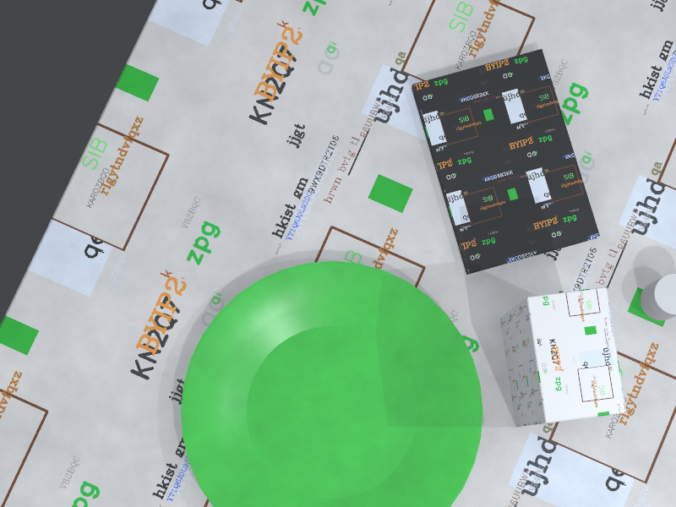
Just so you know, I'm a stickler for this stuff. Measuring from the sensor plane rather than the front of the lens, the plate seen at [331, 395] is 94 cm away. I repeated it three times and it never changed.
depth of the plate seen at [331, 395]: 94 cm.
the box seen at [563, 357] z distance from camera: 80.9 cm.
